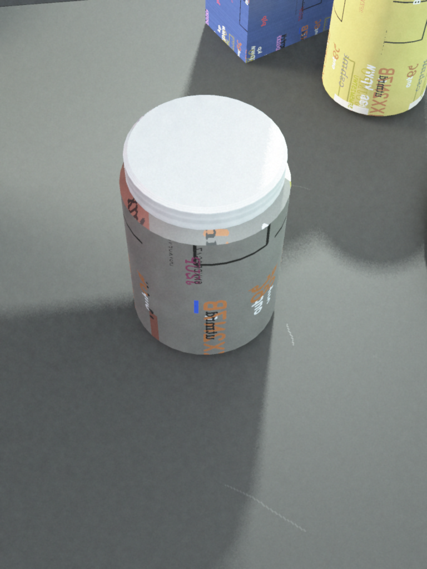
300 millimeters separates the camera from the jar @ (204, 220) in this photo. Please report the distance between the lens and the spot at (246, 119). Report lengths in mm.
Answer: Around 324 millimeters.
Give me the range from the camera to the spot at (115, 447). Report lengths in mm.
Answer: Around 354 millimeters.
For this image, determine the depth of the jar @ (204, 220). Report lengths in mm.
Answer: 300 millimeters.
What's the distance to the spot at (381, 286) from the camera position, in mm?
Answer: Around 407 millimeters.
